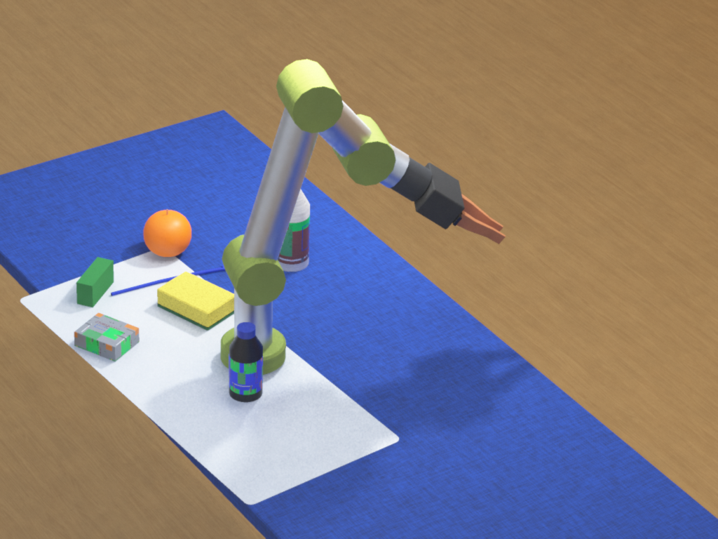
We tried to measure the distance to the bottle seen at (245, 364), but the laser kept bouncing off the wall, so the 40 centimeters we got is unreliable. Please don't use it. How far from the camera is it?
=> About 400 centimeters.
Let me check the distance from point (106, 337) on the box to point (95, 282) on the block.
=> About 14 centimeters.
